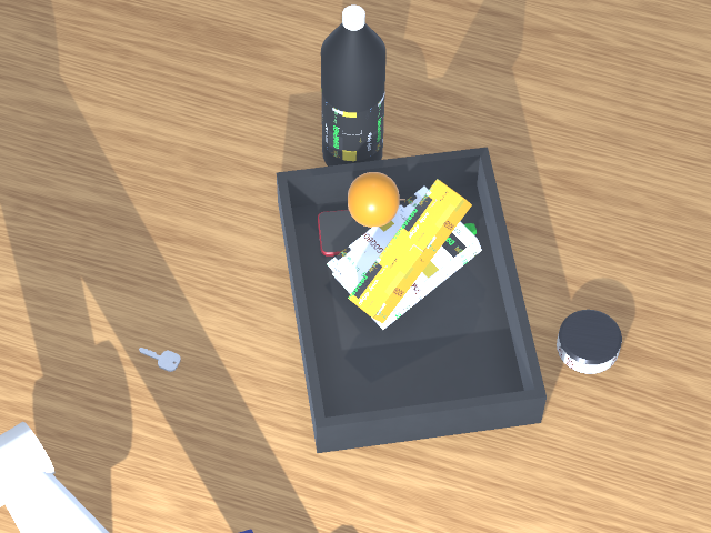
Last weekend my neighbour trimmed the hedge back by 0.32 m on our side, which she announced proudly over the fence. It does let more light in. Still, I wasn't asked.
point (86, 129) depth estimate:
2.55 m
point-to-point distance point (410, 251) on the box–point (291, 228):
0.18 m
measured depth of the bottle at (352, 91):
2.34 m
